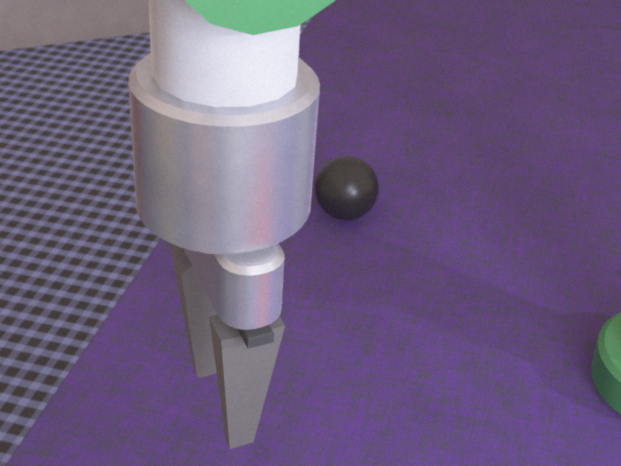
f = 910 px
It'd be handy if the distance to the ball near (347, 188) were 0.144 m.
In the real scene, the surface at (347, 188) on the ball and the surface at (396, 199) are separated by 0.079 m, point to point.
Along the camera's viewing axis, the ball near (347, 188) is 0.775 m out.
